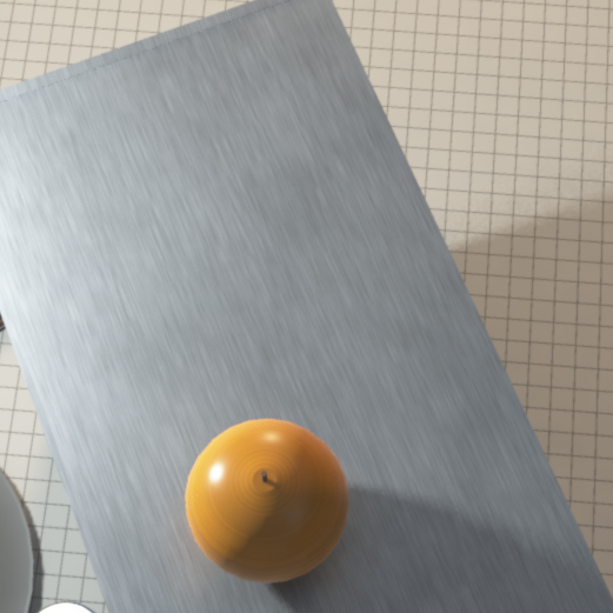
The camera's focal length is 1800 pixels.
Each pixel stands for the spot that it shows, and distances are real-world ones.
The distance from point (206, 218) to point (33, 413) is 48.8 cm.
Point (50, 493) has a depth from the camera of 135.3 cm.
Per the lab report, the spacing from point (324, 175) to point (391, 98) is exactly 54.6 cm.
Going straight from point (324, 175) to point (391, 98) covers 54.6 cm.
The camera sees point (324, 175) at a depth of 94.2 cm.
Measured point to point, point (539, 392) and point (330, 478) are 58.4 cm apart.
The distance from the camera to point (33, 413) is 137.9 cm.
